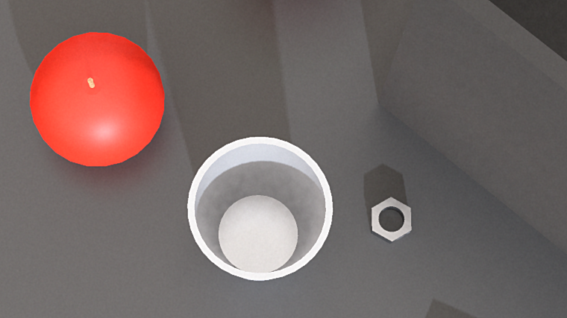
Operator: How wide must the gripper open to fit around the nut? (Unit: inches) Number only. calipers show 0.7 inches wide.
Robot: 0.7
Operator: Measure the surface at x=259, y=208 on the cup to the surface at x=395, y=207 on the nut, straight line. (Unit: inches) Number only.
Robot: 2.1
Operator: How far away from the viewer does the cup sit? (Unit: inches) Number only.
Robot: 27.2
